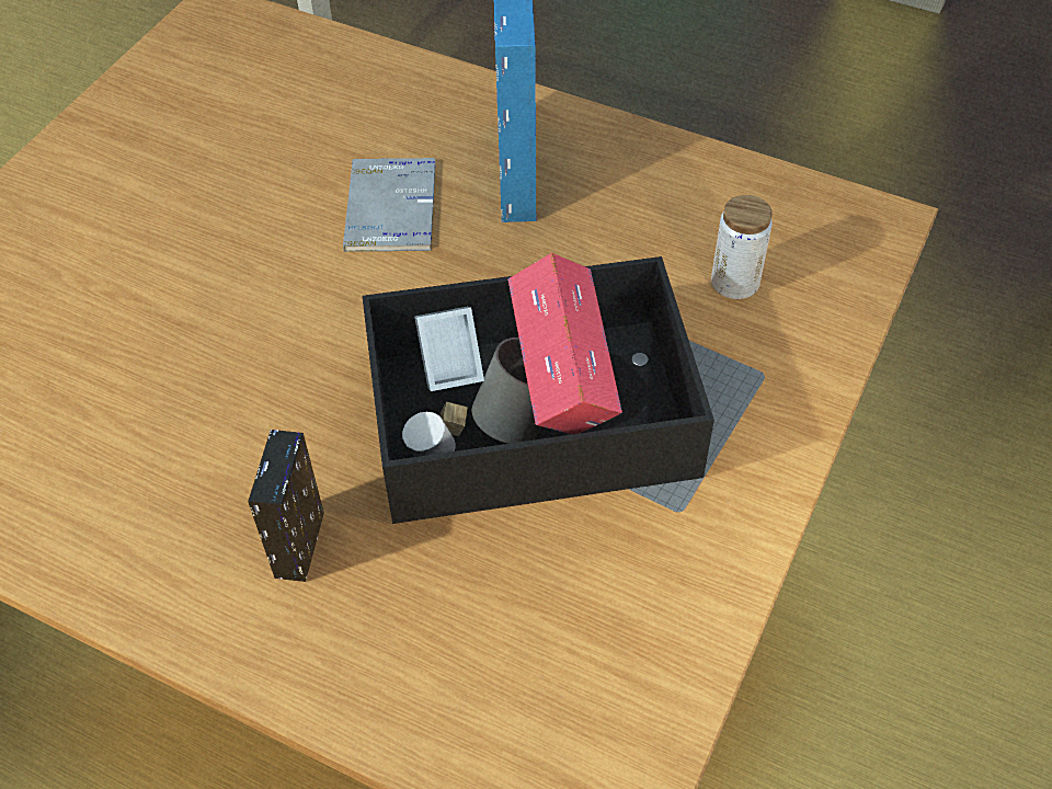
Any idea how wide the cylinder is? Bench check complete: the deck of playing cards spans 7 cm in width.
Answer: 6 cm
